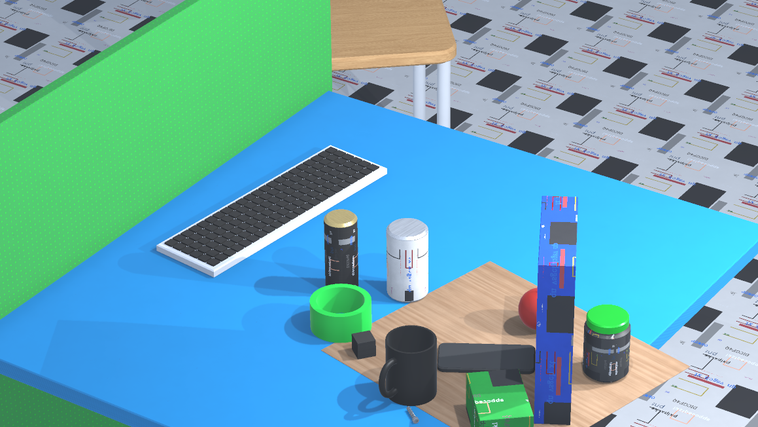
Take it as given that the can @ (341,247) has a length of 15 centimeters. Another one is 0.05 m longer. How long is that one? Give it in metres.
It works out to 0.2 m.
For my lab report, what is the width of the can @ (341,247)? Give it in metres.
0.07 m wide.
